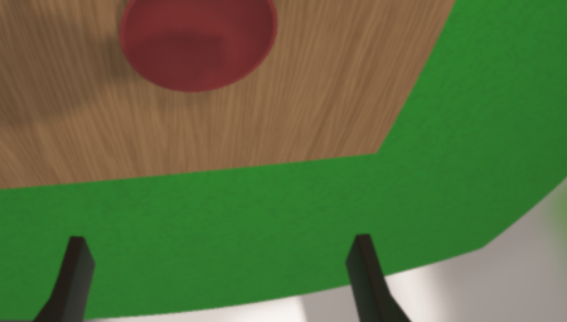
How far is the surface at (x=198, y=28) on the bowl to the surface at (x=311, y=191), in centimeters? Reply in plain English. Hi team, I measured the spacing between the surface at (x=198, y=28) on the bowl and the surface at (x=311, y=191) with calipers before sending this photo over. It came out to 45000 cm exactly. That 45000 cm doesn't fit this picture. I'd estimate 210 cm.
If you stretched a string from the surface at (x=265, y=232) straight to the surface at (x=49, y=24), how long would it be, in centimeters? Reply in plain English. The distance is about 254 cm.
